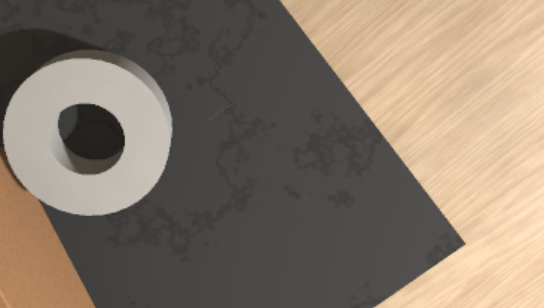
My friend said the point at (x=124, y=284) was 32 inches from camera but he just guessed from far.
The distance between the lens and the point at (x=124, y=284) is 14 inches.
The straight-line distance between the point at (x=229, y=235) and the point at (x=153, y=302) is 2 inches.
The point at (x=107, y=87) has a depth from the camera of 12 inches.
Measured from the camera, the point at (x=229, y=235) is 13 inches away.
